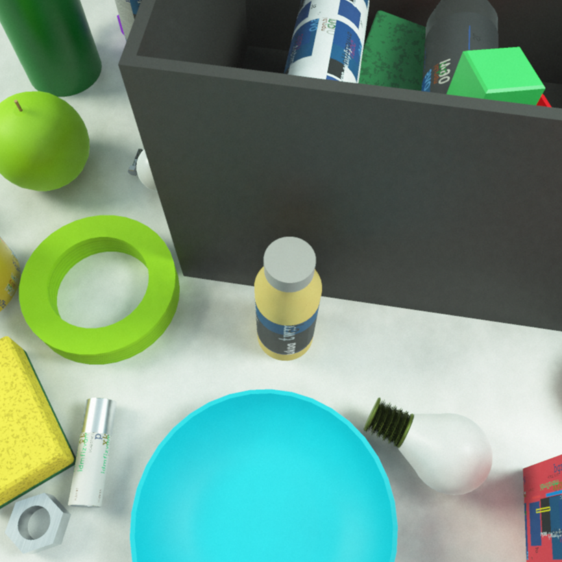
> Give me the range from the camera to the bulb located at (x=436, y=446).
Around 0.365 m
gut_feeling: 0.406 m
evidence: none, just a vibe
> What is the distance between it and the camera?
Around 0.365 m
